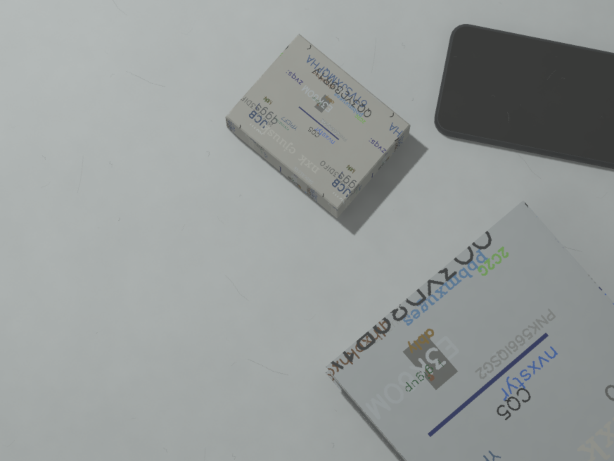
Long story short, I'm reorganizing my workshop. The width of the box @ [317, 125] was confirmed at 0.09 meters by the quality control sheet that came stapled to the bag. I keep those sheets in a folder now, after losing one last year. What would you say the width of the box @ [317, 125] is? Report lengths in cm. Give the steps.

Real span ≈ 9.0 cm (your figure)
There's nothing to calculate: the width is 9.0 cm.
